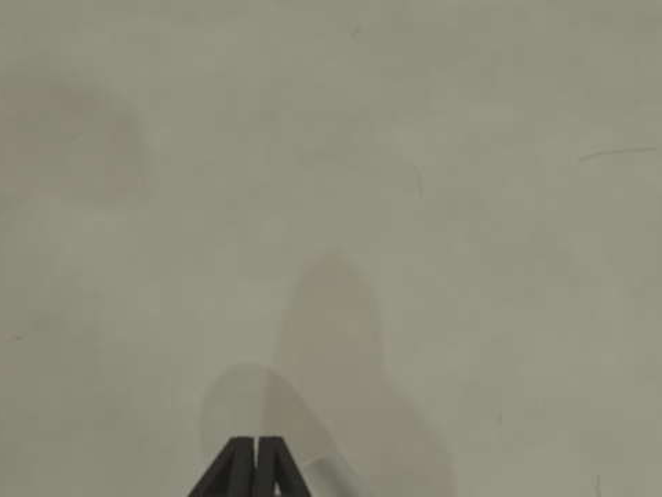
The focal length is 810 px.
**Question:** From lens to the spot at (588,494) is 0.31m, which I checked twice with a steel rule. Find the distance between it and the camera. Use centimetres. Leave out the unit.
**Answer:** 31

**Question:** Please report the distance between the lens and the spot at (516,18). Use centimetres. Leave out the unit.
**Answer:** 46.7

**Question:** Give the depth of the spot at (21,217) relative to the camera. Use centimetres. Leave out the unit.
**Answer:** 38.7

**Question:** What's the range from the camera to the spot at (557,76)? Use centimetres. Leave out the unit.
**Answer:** 44

